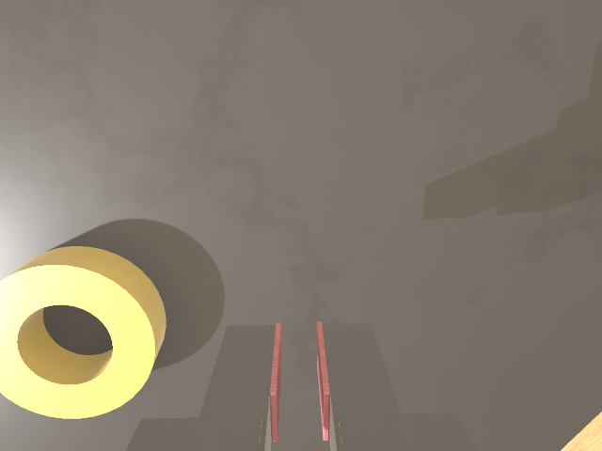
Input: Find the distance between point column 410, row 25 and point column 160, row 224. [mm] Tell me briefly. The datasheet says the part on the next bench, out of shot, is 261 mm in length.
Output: Between point column 410, row 25 and point column 160, row 224, the distance is 115 mm.
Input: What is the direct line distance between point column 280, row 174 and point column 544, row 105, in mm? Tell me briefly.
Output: The distance from point column 280, row 174 to point column 544, row 105 is 102 mm.
